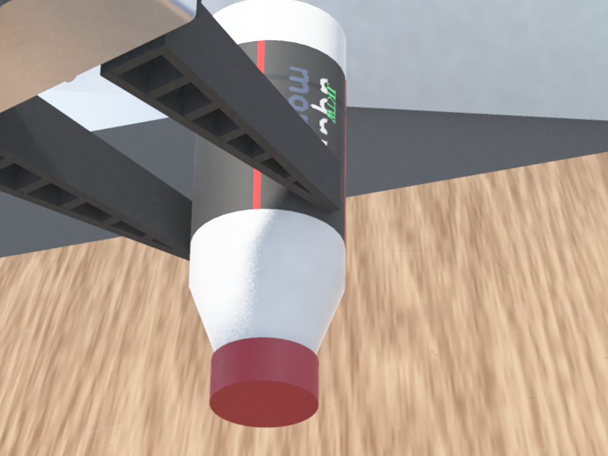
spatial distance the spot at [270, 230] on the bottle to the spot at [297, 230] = 0.008 metres
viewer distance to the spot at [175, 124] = 4.76 metres
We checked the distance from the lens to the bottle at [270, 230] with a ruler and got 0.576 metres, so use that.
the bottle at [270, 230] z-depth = 0.576 metres
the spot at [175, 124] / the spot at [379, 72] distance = 0.519 metres
